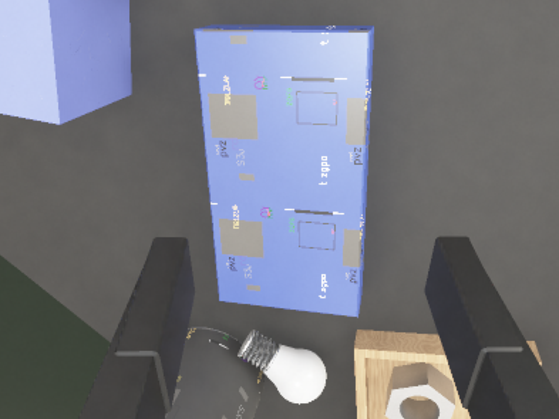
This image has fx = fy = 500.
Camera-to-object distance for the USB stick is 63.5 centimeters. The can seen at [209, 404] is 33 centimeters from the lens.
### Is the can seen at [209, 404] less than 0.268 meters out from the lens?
no

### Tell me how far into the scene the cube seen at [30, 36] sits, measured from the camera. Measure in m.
0.243 meters

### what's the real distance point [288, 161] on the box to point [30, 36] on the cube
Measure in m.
0.144 meters

